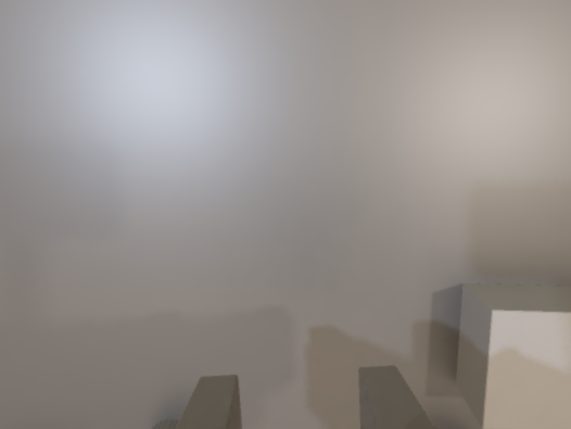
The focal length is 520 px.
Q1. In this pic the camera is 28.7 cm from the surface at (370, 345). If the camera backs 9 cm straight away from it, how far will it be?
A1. 37.7 cm.

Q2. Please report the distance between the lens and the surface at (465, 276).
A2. Approximately 27.9 cm.

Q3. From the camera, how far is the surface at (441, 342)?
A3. Approximately 28.5 cm.

